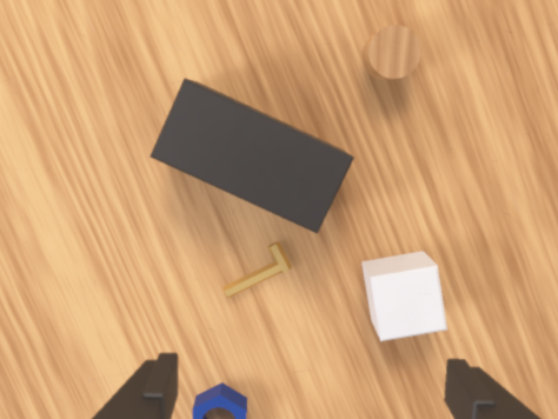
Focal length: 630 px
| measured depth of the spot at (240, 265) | 12 in |
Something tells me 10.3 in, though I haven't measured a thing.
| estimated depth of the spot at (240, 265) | 12 in |
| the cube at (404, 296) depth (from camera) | 10.9 in |
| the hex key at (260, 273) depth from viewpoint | 11.8 in |
